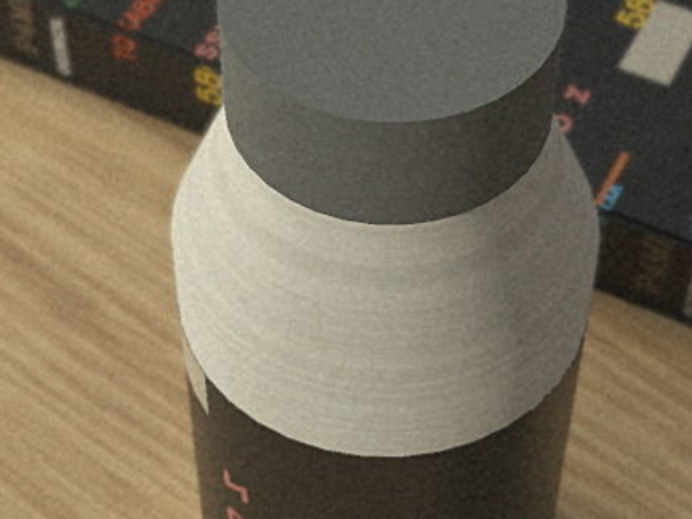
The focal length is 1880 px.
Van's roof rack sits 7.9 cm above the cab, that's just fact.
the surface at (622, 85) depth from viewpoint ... 26.8 cm.
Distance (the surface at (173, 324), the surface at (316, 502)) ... 7.9 cm.
